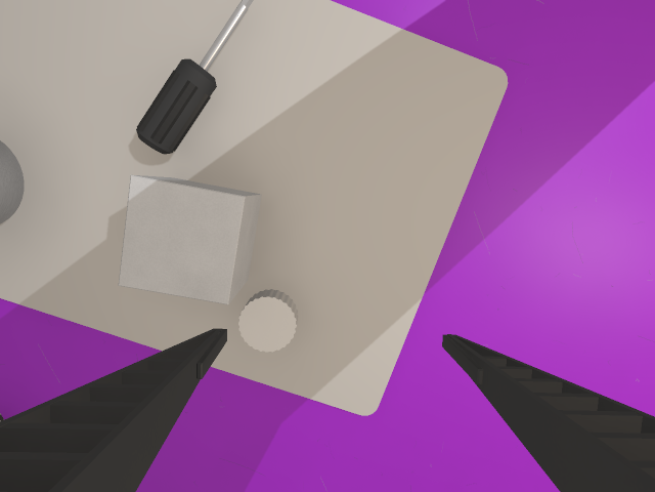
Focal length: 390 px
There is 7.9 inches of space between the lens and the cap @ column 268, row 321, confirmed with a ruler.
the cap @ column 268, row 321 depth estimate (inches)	7.9
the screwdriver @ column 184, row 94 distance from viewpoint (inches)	7
